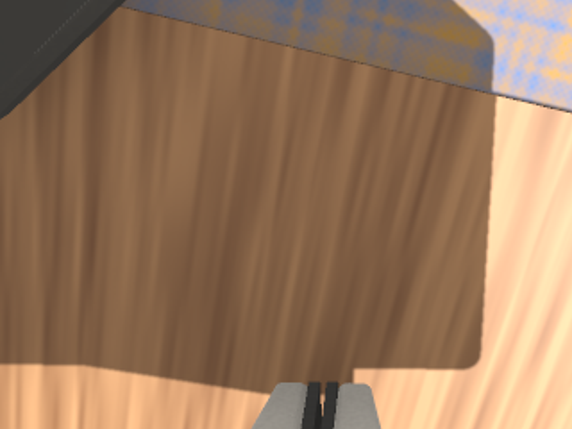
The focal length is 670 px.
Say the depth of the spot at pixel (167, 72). That's 10.5 centimetres.
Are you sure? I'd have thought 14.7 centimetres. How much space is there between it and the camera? The depth is 10.5 centimetres.
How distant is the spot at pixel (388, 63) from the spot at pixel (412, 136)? They're about 1.2 centimetres apart.
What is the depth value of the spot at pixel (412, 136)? It's 10.3 centimetres away.
